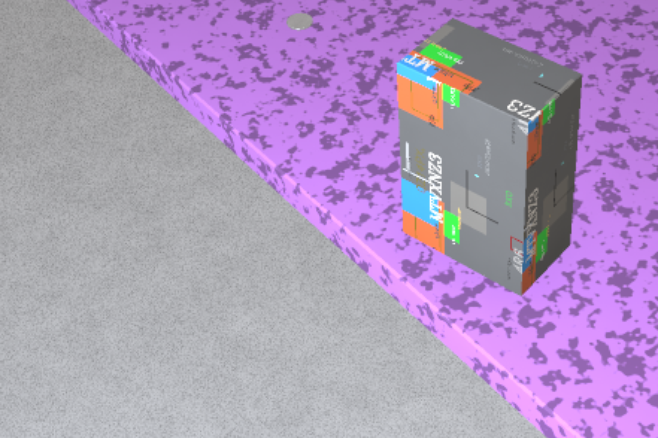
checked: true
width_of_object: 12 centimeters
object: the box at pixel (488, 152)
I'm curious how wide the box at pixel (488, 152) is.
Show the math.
Actual size = 12.0 cm (from the question)
No estimate is needed, so the answer is 12.0 cm.
